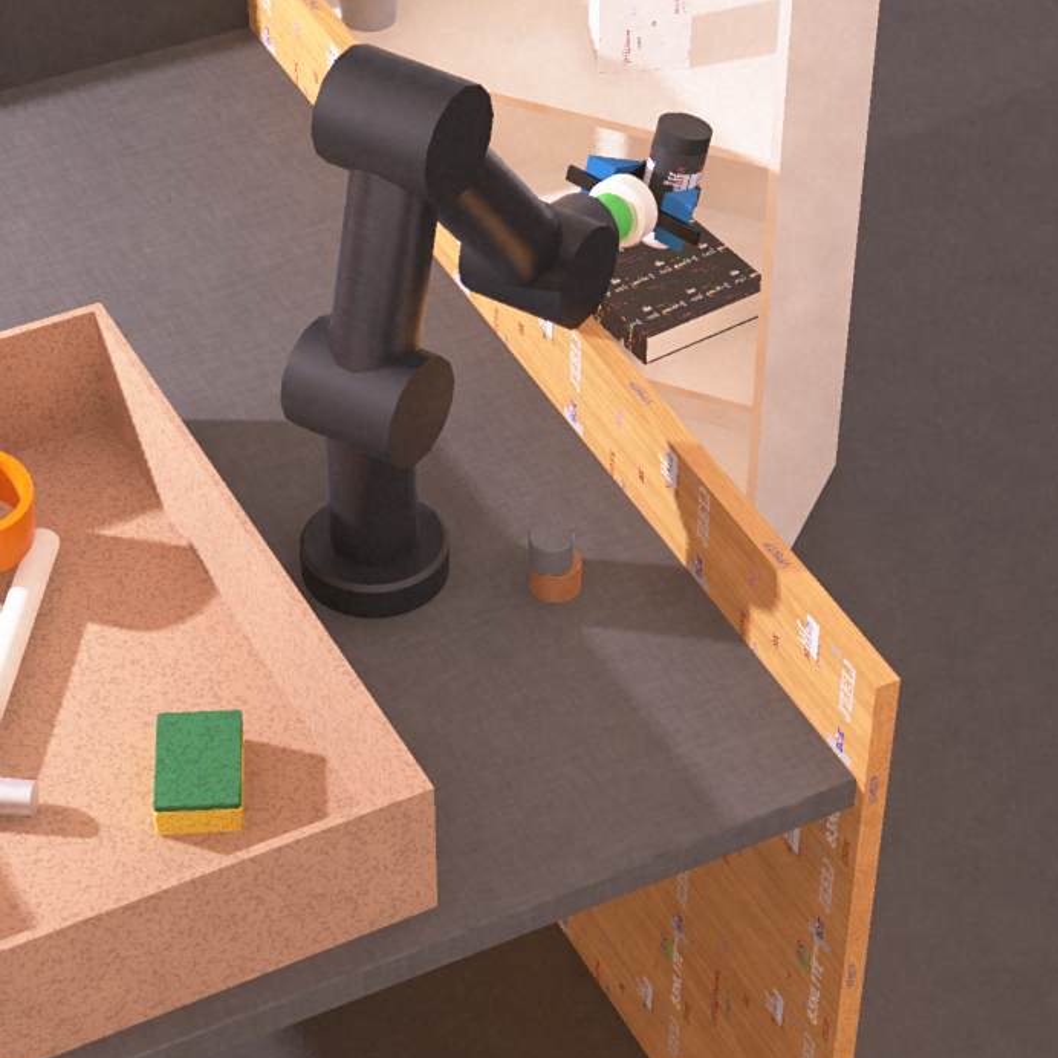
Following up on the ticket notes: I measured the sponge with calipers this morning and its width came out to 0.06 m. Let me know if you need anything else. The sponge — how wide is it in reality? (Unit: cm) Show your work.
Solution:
Real span = 6.0 cm (as stated)
There's nothing to calculate: the width is 6.0 cm.
